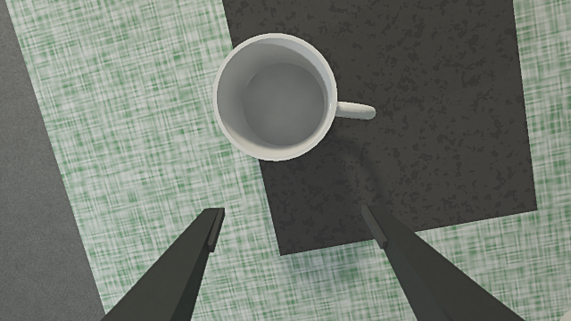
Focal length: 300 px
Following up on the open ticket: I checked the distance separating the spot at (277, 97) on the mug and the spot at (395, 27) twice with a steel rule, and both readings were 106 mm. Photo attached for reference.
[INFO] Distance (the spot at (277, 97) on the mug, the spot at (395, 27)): 106 mm
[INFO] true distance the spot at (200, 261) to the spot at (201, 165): 188 mm
